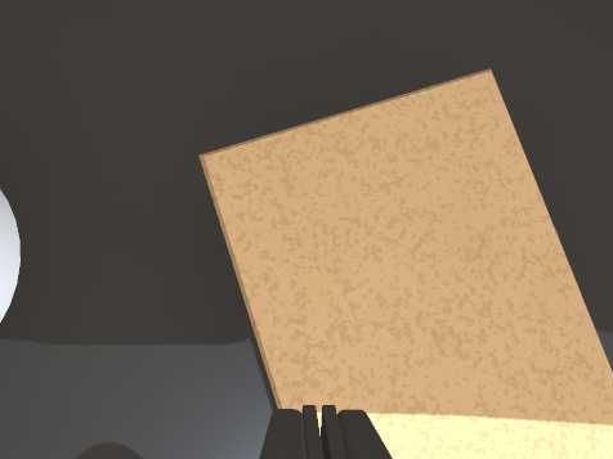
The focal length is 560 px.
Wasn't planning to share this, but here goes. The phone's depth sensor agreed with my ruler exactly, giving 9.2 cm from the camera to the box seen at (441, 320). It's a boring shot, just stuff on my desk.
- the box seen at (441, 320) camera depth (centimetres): 9.2
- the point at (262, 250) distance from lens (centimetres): 9.1
